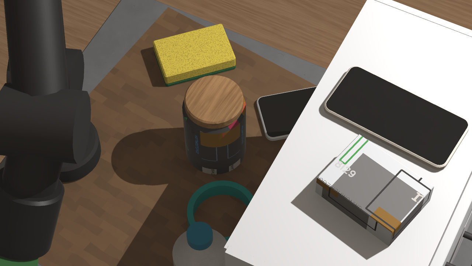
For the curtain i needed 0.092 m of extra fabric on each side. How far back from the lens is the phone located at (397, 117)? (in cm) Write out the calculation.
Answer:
Real span ≈ 14.5 cm
Endpoints: (336, 85), (457, 148)
Span in the image = √((457 - 336)² + (148 - 85)²) = 136 px
Focal length ≈ 1060 px
Depth = focal length × real span / span in the image = 1060 × 14.5 / 136 = 113.0 cm
